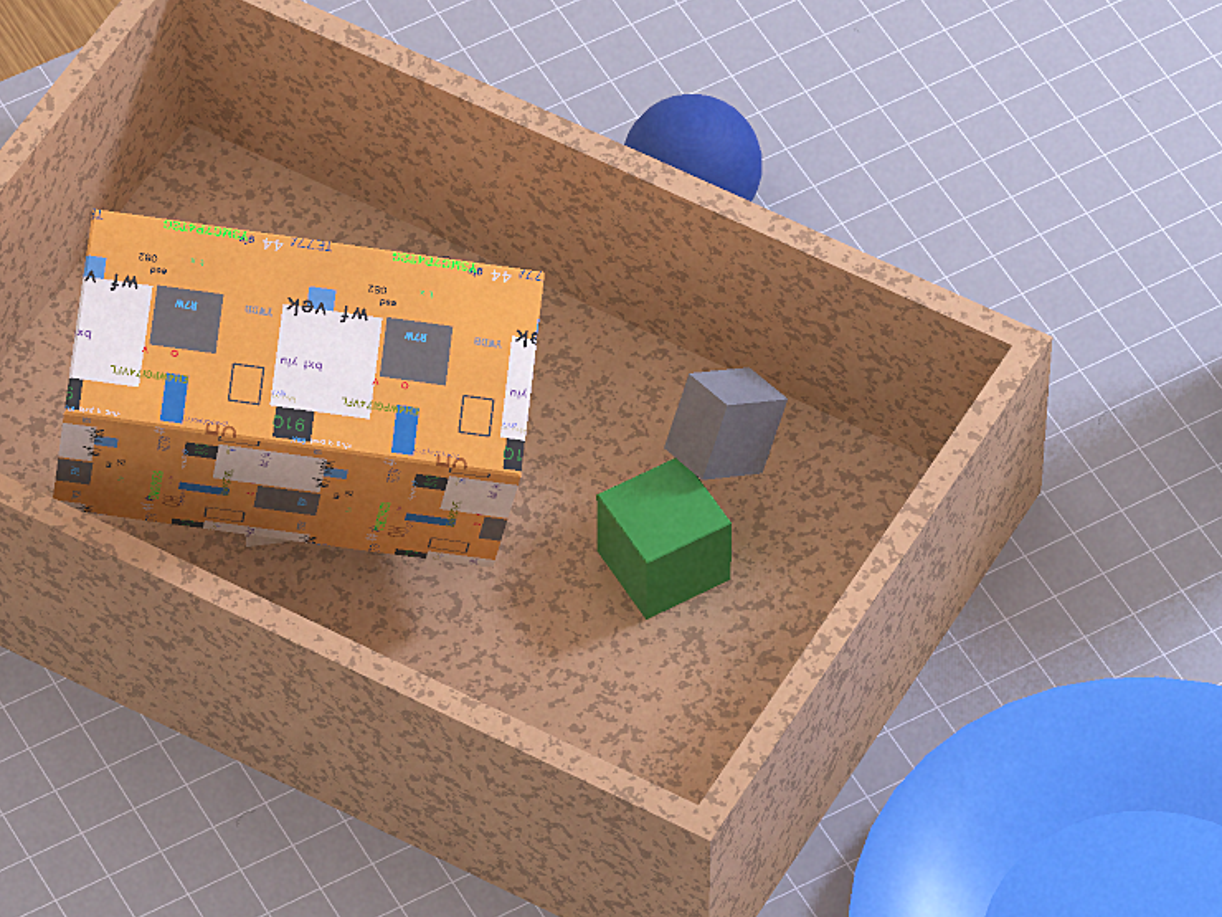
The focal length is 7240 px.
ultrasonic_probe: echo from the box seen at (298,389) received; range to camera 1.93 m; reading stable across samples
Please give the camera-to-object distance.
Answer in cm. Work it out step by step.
Depth ≈ 193.0 cm (given)
Answer: 193.0 cm
